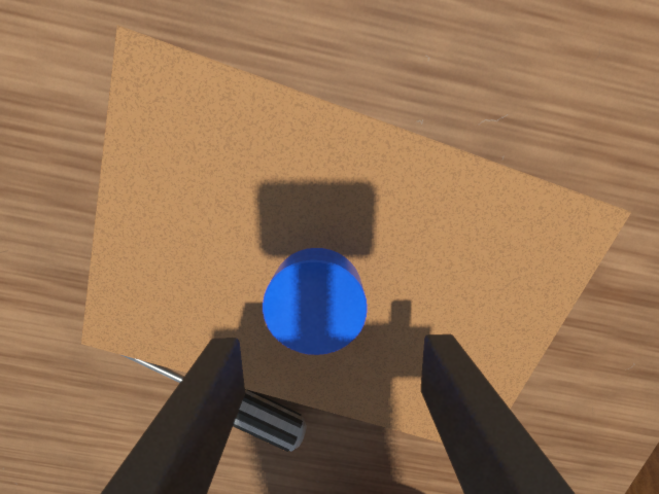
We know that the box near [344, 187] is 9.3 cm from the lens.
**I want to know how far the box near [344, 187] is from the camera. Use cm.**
9.3

